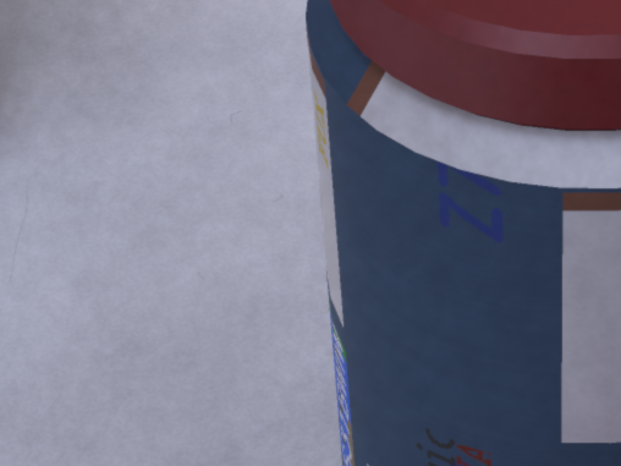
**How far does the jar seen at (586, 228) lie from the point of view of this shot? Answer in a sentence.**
It's roughly 32 centimetres from the lens.

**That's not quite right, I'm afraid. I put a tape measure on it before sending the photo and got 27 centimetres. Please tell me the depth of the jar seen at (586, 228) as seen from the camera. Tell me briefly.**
According to the information above, 27 centimetres.

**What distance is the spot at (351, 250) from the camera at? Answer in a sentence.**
It's 30 centimetres away.

